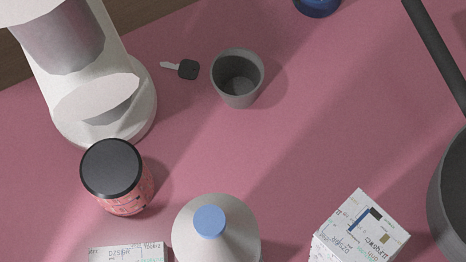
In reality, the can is 0.07 m wide.
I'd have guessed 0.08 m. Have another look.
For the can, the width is 0.07 m.
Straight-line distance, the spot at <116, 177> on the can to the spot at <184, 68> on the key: 0.21 m.
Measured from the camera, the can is 1.06 m away.
